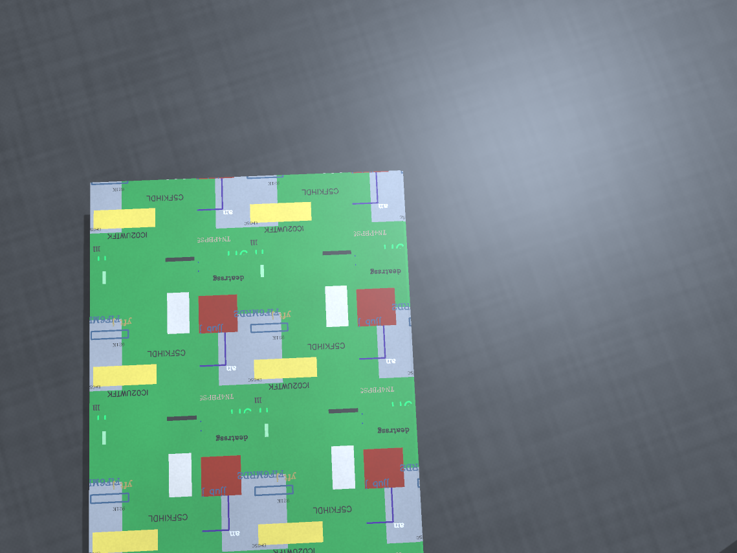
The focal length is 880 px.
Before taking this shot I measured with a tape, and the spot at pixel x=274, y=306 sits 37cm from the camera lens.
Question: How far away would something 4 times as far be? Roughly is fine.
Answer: 148cm

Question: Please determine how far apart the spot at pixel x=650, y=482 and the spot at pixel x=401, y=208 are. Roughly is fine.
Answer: 16cm

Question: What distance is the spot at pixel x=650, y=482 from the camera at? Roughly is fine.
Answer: 39cm

